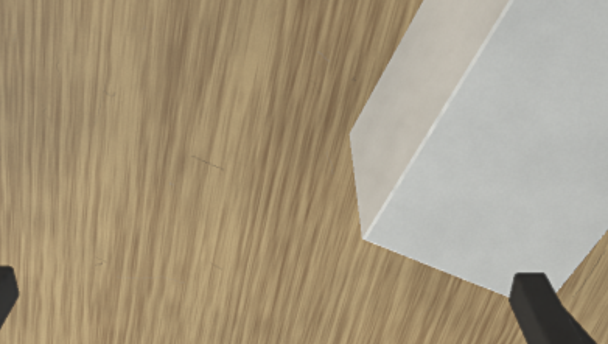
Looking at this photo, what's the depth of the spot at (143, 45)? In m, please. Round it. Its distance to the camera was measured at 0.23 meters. 0.23 meters.
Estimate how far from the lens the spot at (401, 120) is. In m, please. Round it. About 0.19 meters.
